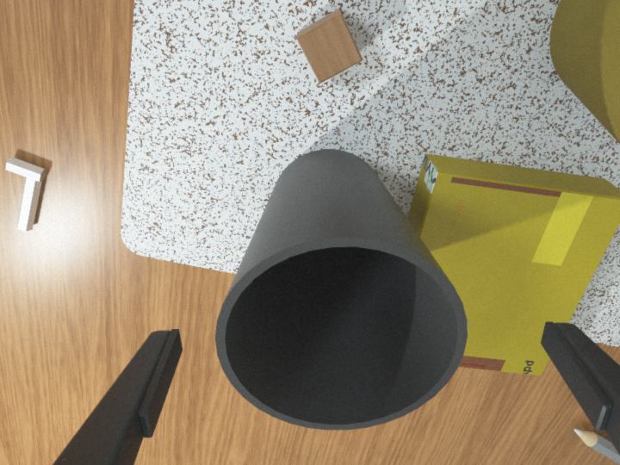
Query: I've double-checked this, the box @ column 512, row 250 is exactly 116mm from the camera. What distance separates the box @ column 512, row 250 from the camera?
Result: That's given as 116mm.
